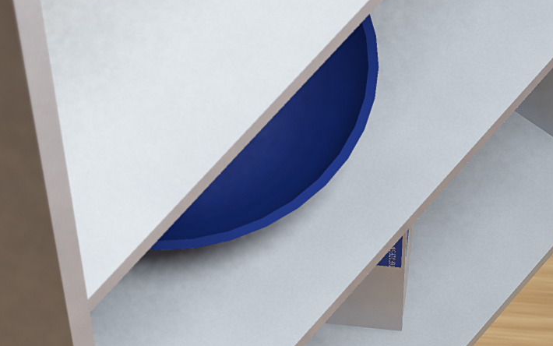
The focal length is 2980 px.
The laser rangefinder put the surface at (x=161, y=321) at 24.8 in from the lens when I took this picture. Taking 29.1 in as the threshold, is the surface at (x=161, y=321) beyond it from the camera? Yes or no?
No.
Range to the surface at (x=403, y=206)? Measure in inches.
25.3 in.
